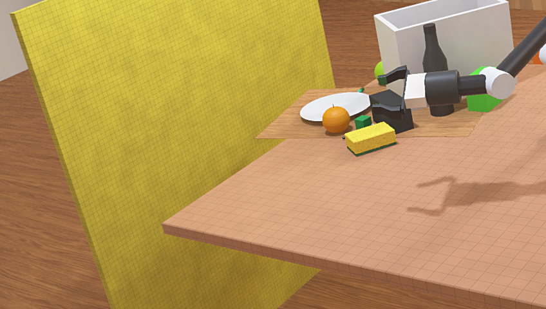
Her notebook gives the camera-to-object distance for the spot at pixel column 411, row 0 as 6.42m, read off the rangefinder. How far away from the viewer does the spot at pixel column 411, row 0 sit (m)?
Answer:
6.42m
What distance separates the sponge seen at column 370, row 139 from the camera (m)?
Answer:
2.24m
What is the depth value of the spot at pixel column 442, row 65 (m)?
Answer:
2.31m
